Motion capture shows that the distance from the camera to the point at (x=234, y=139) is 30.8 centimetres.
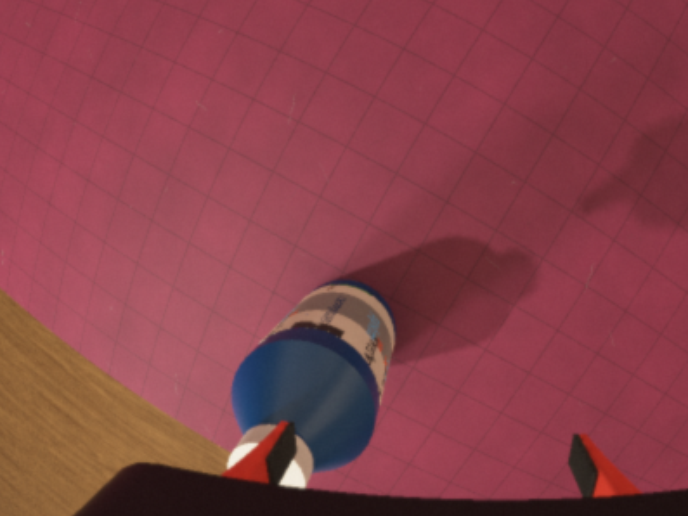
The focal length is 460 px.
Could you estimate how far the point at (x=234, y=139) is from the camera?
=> 30.8 centimetres.
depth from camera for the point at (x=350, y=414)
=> 18.5 centimetres.
